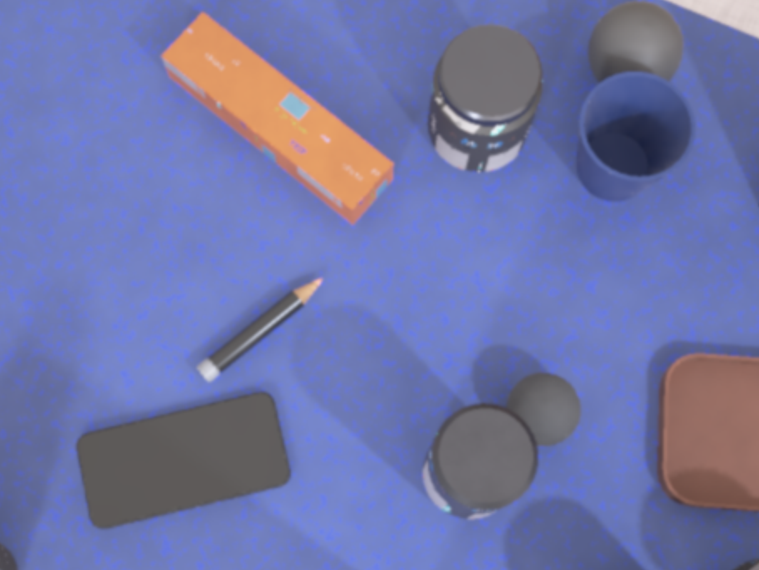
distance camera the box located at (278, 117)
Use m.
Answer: 0.816 m
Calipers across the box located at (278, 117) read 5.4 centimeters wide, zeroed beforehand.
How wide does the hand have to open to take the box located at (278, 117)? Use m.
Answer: 0.054 m
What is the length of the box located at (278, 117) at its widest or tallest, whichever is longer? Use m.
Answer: 0.198 m
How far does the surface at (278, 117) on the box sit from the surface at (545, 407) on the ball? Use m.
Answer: 0.3 m
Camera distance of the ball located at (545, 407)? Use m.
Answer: 0.797 m
